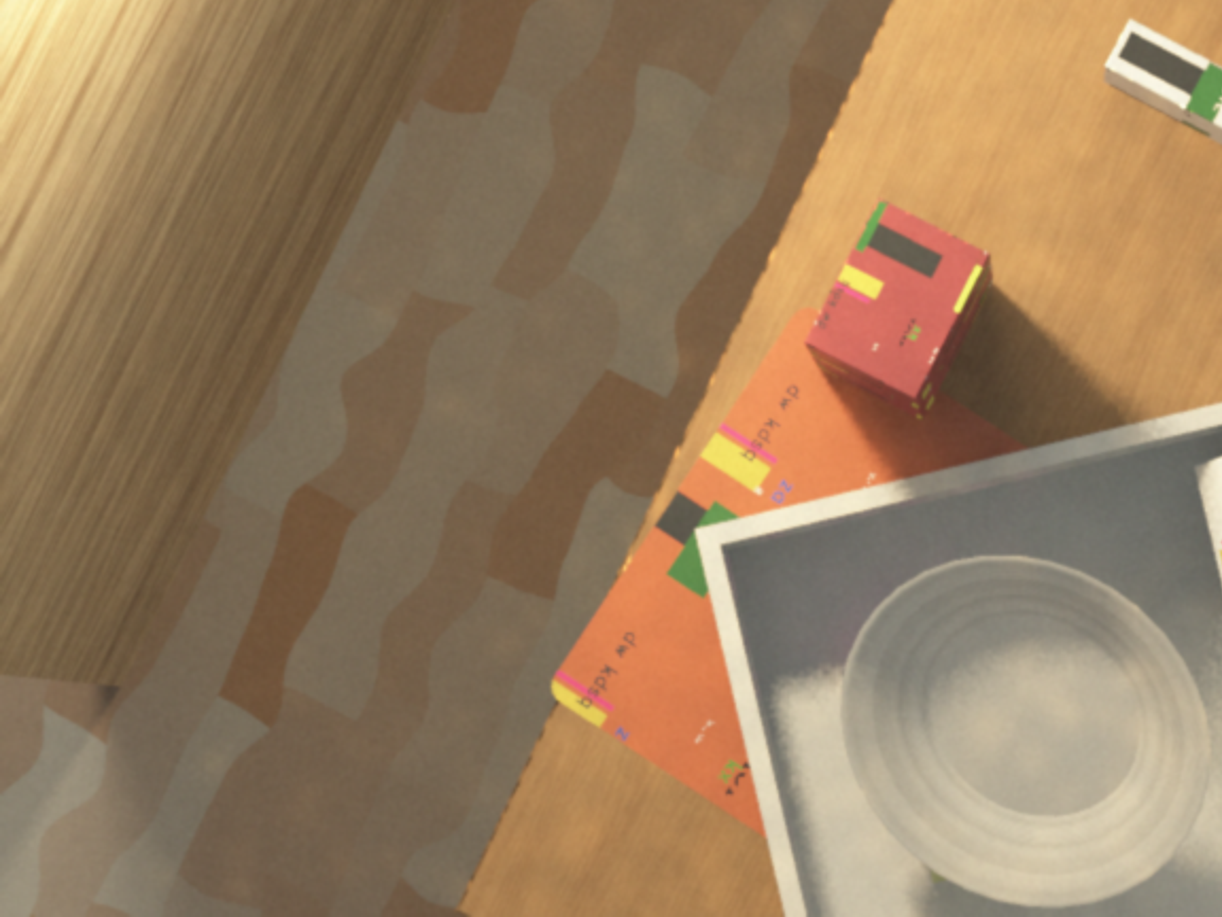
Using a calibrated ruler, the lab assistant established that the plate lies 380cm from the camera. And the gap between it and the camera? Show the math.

Distance ≈ 380.0 cm, as given
Answer: 380.0 cm
